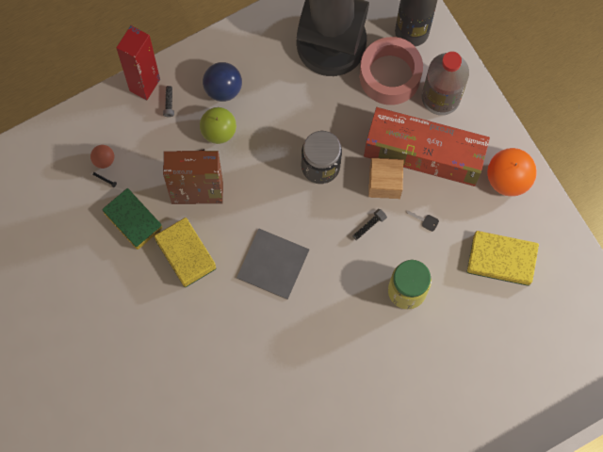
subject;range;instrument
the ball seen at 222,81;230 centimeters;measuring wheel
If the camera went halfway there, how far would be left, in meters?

1.15 metres

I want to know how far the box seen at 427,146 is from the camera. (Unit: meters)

2.26 metres

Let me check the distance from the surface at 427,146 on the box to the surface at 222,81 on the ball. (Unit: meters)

0.35 metres

